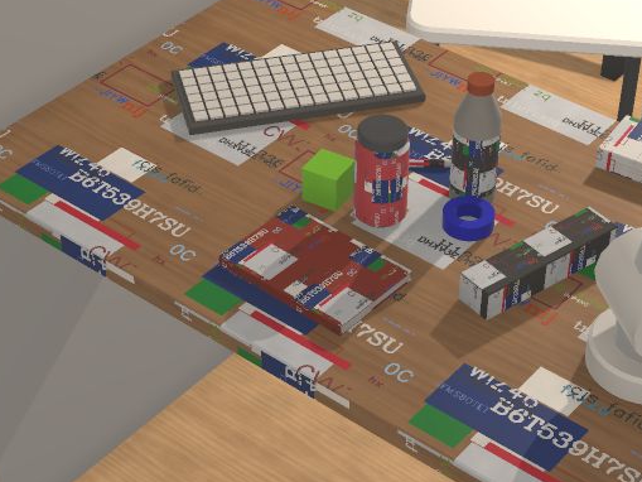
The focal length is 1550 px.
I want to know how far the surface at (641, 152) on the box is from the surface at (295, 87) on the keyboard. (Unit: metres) Roughly 0.44 meters.
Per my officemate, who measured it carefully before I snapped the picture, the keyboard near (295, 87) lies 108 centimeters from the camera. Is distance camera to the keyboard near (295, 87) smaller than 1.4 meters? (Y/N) Y.
